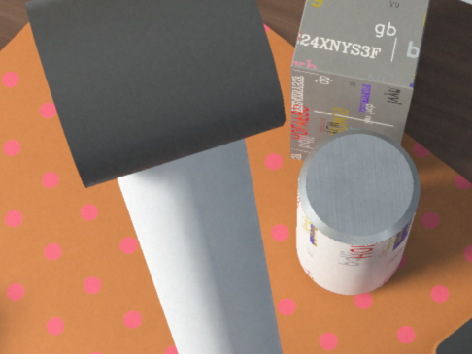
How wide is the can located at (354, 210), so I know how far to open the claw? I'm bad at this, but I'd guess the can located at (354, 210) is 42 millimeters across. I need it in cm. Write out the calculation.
Depth ≈ 74.3 cm
Edge pixels: (297, 210), (413, 213)
Size in pixels = sqrt((413 - 297)^2 + (213 - 210)^2) = 116 px
Focal length ≈ 1380 px
True size = depth * size in pixels / focal length = 74.3 * 116 / 1380 = 6.2 cm
